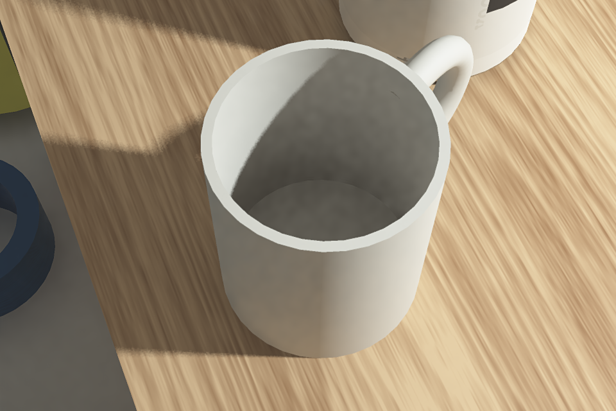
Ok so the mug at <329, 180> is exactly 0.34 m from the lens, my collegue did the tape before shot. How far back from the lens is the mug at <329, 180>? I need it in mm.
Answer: The z-distance from the camera to the mug at <329, 180> is 340 millimetres.
